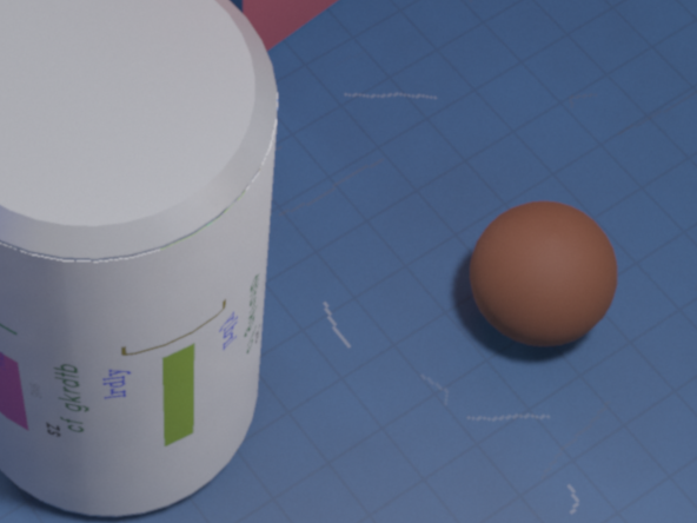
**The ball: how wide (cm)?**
roughly 3.2 cm

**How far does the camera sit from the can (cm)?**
Depth: 33 cm.

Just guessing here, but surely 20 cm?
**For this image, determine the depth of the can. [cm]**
Roughly 33 cm.

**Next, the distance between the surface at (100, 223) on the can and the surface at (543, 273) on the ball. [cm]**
They're about 13.7 cm apart.

